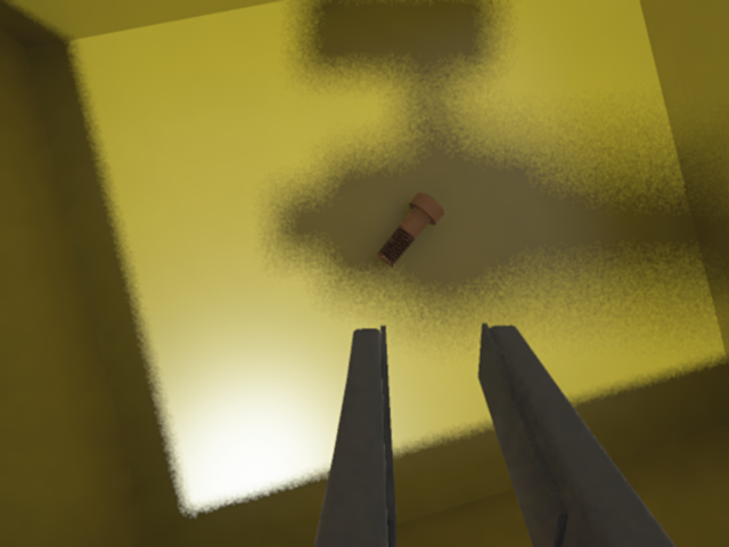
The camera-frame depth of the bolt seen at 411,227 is 7 inches.
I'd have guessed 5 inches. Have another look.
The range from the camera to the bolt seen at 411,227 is 7 inches.
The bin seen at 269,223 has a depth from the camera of 7 inches.
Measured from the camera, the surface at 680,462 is 7 inches away.
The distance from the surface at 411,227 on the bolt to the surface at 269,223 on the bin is 2 inches.
